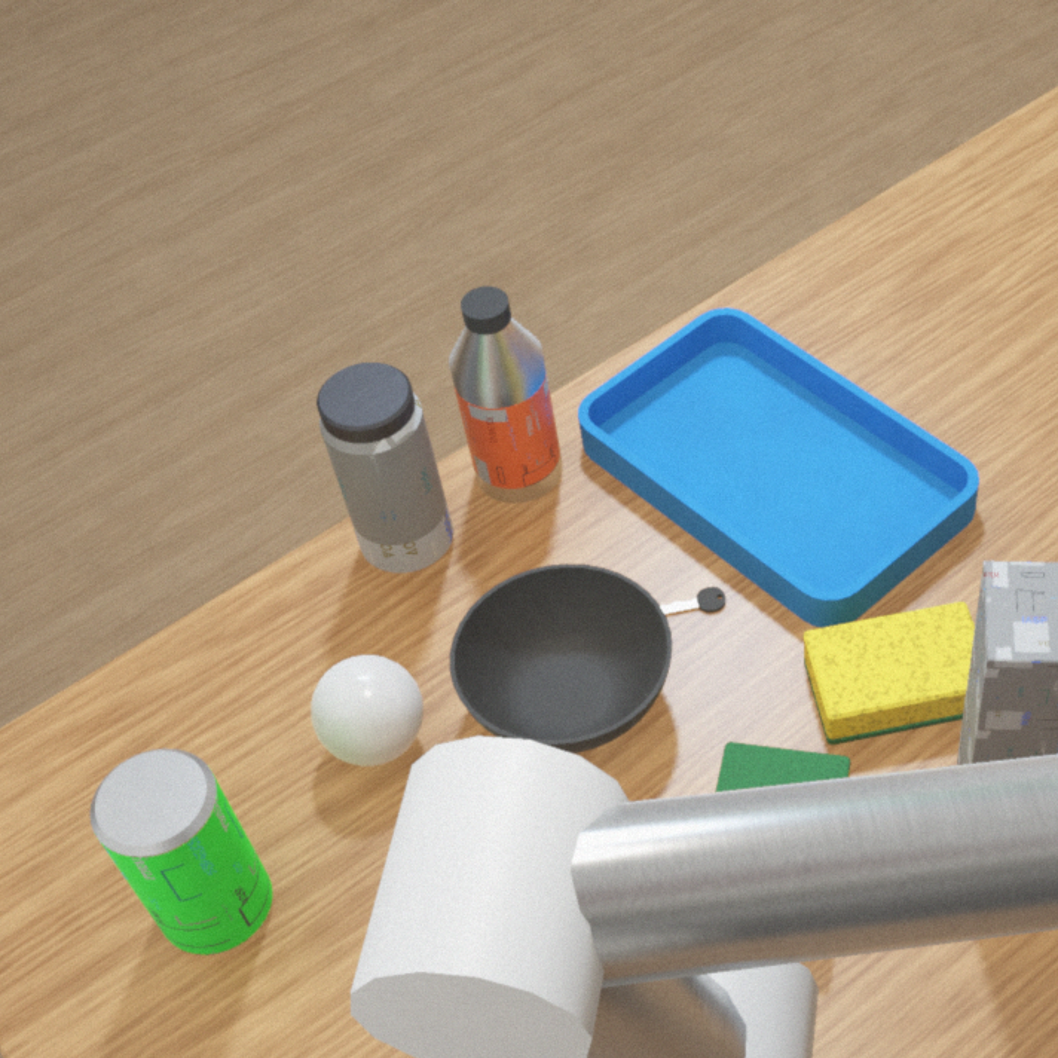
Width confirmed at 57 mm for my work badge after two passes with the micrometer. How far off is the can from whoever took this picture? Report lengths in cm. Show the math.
Physical span: about 6.4 cm
Edge pixels: (131, 886), (235, 817)
Span in the image = sqrt((235 - 131)^2 + (886 - 817)^2) = 125 px
Focal length: about 1670 px
Distance = focal length * physical span / span in the image = 1670 * 6.4 / 125 = 85.5 cm
